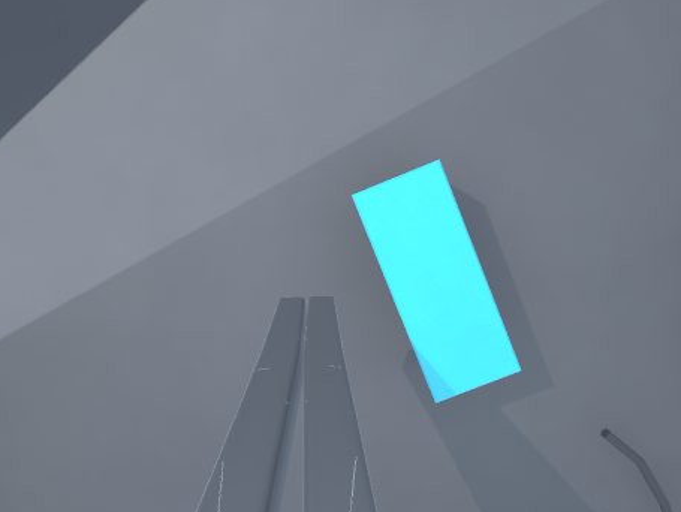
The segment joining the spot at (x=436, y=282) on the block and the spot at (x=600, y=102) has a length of 4.1 in.
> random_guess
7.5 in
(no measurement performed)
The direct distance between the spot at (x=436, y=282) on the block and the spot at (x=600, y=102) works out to 4.1 in.
